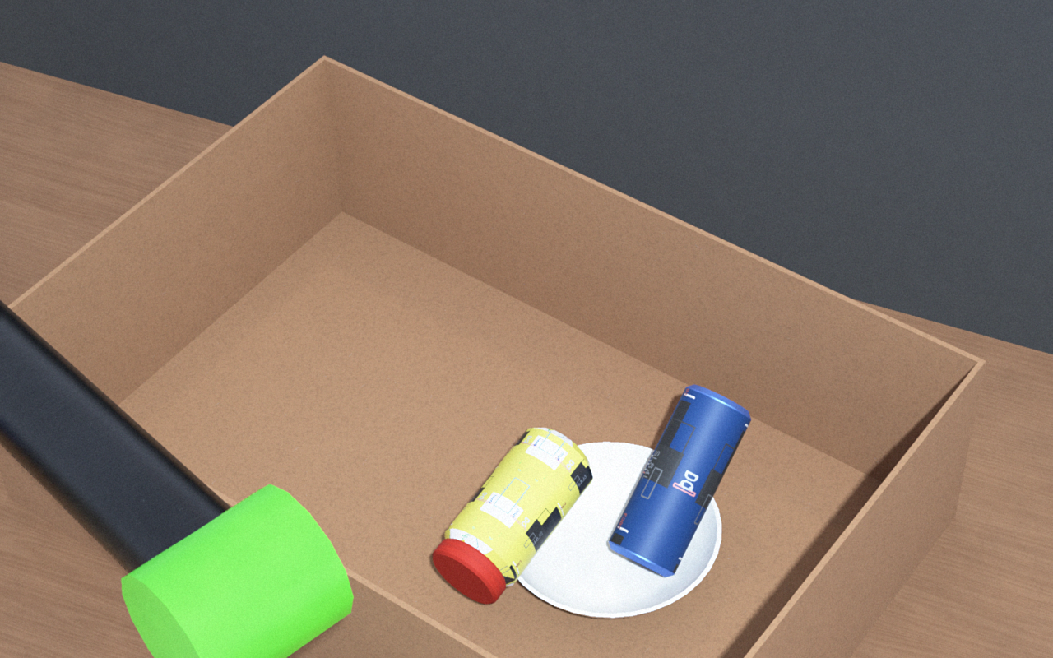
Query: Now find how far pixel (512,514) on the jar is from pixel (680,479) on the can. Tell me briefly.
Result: About 0.4 ft.
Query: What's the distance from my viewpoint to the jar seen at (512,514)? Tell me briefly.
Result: The camera is 4.7 ft from the jar seen at (512,514).
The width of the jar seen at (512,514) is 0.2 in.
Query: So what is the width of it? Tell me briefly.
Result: That 0.2 in doesn't fit this picture. I'd estimate 0.2 ft.
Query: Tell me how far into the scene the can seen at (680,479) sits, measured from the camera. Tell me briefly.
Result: The camera is 4.9 ft from the can seen at (680,479).
